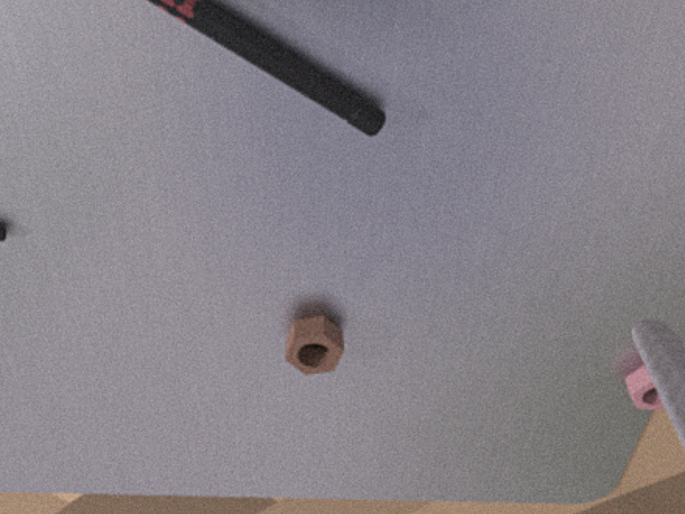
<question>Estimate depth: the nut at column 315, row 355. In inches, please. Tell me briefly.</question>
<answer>Around 9.9 inches.</answer>
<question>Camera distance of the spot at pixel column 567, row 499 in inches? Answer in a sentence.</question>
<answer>The spot at pixel column 567, row 499 sits about 12.5 inches away.</answer>
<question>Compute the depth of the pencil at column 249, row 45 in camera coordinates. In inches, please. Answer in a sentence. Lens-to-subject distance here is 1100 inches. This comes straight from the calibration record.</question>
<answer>Roughly 6.9 inches. The 1100 inches figure must have the wrong number or unit.</answer>
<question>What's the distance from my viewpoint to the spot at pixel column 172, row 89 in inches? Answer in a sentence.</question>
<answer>I'd estimate 7.5 inches.</answer>
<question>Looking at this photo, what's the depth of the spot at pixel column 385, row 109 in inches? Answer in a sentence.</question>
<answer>It's roughly 7.7 inches from the lens.</answer>
